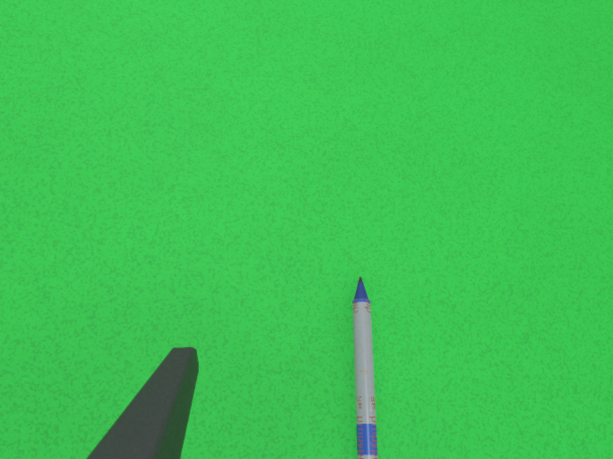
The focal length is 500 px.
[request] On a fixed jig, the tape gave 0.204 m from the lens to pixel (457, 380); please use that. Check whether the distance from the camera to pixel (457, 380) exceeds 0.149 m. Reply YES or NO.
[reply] YES
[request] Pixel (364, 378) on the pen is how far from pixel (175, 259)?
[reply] 0.088 m
